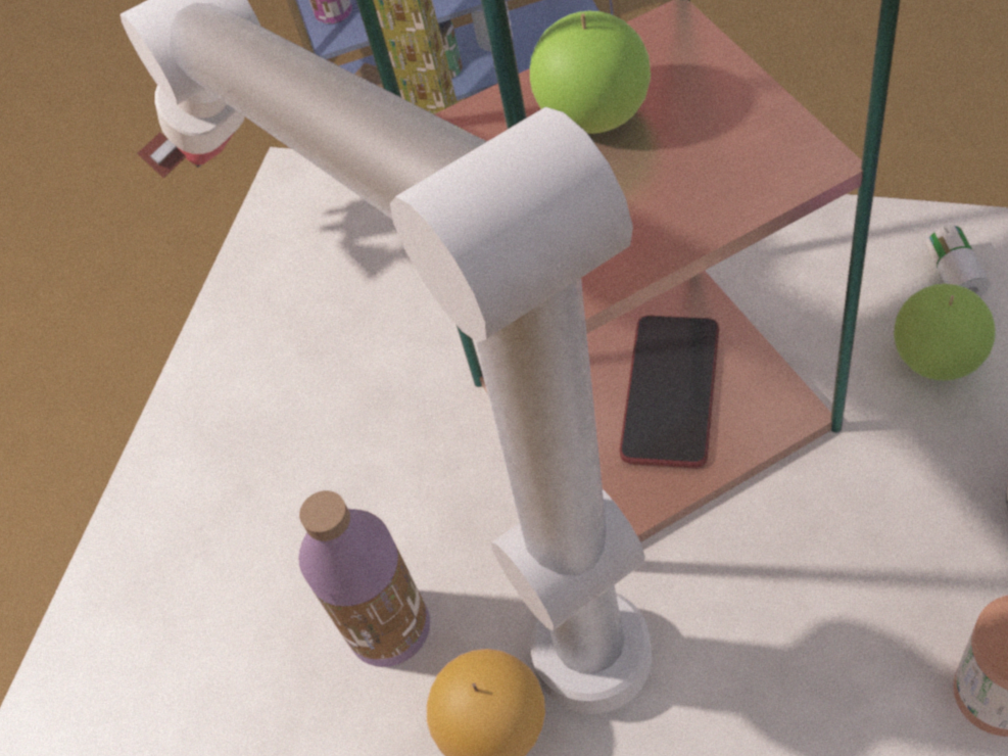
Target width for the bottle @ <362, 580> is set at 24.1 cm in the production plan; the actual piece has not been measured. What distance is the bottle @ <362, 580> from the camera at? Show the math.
Physical size ~ 6.2 cm
Endpoints: (317, 599), (400, 555)
Size in pixels = sqrt((400 - 317)**2 + (599 - 555)**2) = 94 px
Focal length ~ 1220 px
Depth = focal length * physical size / size in pixels = 1220 * 6.2 / 94 = 80.5 cm
